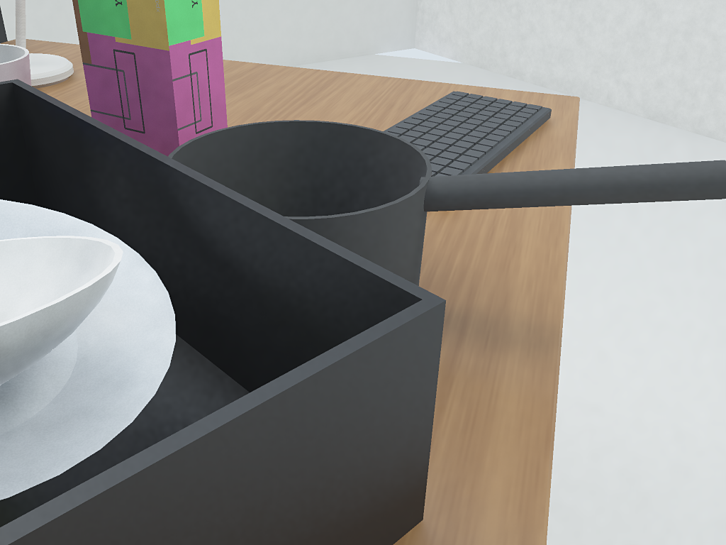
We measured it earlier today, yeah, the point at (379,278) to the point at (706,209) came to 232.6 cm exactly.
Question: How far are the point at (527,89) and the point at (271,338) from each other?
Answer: 340 cm.

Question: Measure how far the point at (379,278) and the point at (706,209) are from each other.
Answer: 232.6 cm.

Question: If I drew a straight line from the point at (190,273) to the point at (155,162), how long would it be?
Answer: 5.3 cm.

